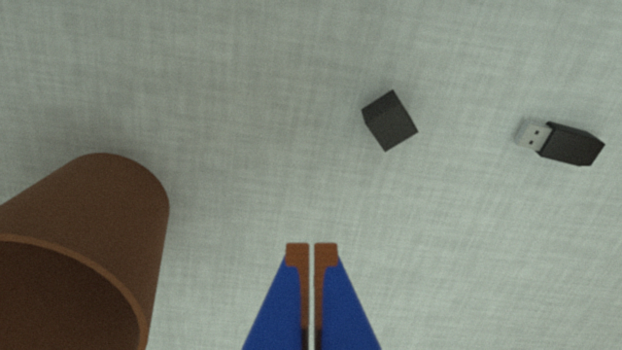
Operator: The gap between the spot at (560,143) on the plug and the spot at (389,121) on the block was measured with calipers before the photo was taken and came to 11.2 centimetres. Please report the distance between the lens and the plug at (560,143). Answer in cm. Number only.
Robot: 27.1
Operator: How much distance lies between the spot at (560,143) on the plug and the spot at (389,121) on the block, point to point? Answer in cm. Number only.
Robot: 11.2
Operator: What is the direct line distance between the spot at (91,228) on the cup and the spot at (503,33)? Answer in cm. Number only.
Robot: 24.3
